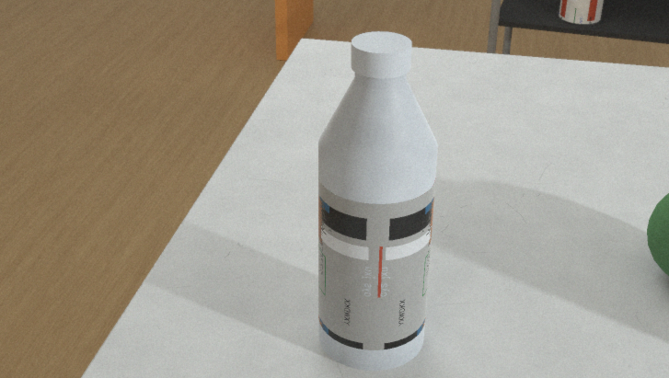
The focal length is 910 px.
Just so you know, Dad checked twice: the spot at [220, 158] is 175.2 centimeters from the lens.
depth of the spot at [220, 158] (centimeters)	175.2
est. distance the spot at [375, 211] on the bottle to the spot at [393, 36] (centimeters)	6.5
